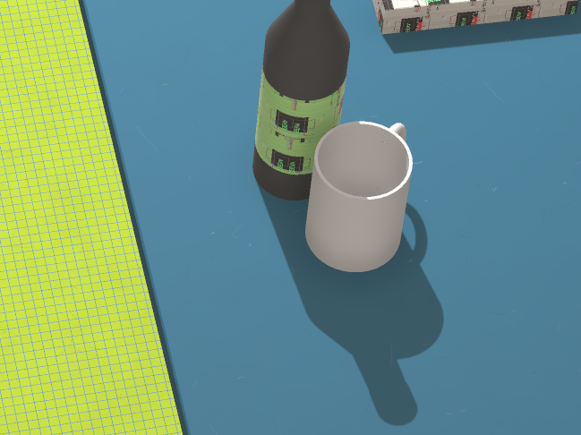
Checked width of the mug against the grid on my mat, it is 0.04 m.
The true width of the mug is 0.04 m.
